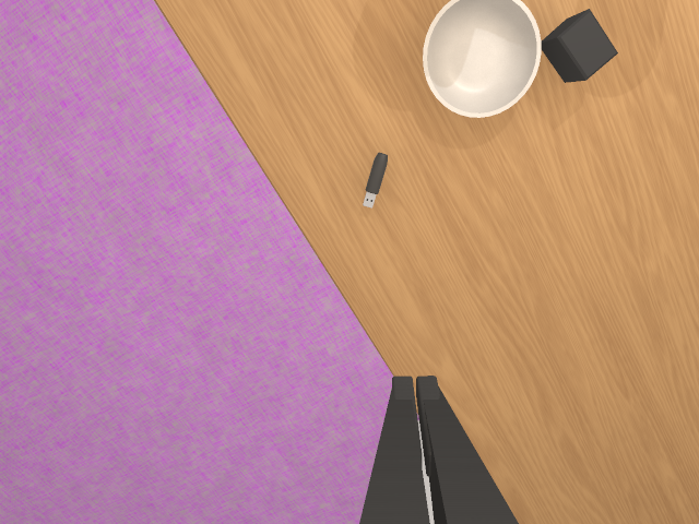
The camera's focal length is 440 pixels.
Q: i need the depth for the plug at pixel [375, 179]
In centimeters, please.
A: Depth: 34.6 centimetres.
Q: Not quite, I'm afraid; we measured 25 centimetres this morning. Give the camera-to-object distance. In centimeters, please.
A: From what you told me, 25 centimetres.
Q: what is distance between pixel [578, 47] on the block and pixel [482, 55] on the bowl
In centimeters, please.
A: 4.7 centimetres
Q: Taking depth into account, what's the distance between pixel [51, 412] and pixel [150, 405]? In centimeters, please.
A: I get 20.6 centimetres.
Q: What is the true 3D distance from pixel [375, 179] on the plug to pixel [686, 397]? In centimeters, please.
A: It comes to 26.8 centimetres.
